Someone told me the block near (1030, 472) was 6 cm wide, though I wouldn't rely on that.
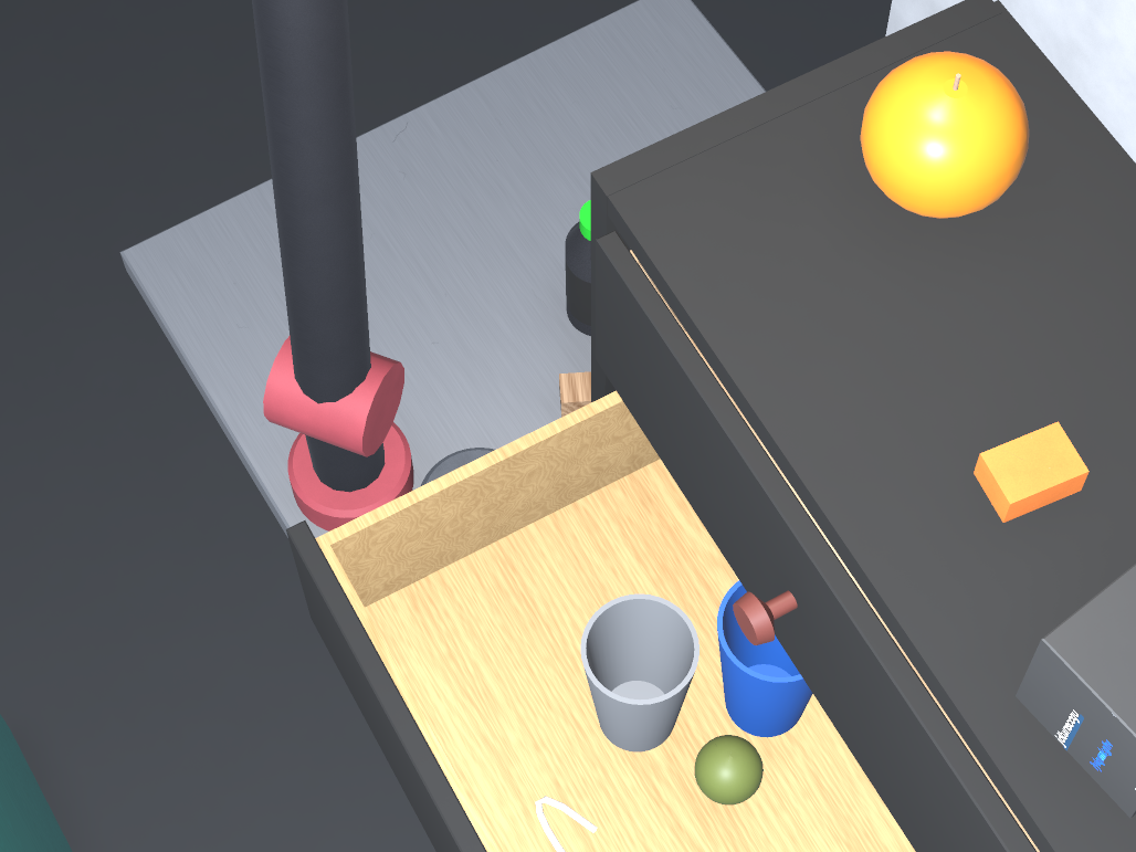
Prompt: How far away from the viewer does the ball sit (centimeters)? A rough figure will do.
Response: 124

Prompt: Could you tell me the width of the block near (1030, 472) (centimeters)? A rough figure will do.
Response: 5

